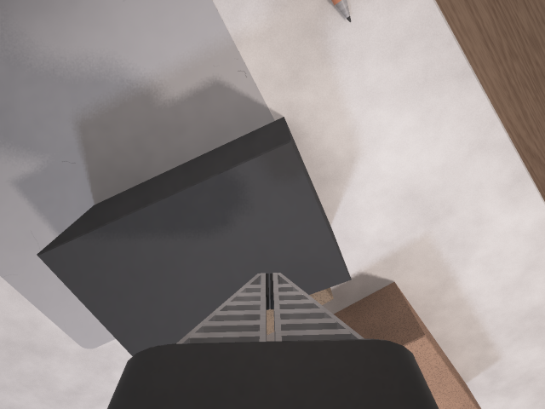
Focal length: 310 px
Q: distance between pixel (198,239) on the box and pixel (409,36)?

7.5 in

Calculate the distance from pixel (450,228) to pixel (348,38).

7.1 in

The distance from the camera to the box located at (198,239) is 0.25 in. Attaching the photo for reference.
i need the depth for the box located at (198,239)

Roughly 7.4 in. The 0.25 in figure must have the wrong number or unit.

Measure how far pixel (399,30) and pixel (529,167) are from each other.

54.2 in

